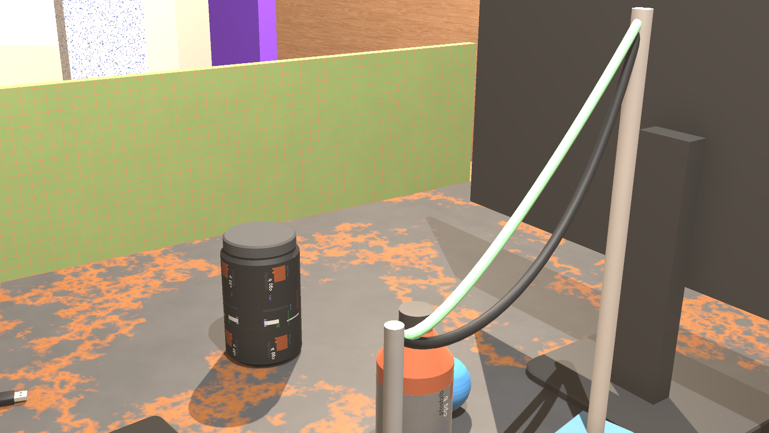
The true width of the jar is 83 mm.
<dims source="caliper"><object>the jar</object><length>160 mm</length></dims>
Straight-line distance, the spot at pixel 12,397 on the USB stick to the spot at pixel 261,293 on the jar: 271 mm.
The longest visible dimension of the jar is 160 mm.
